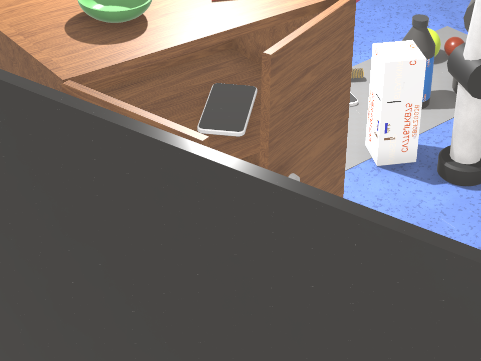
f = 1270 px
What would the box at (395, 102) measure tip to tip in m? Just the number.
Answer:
0.21
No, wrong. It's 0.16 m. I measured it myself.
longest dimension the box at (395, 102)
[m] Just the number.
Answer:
0.16
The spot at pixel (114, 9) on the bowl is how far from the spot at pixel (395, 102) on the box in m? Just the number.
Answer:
0.44
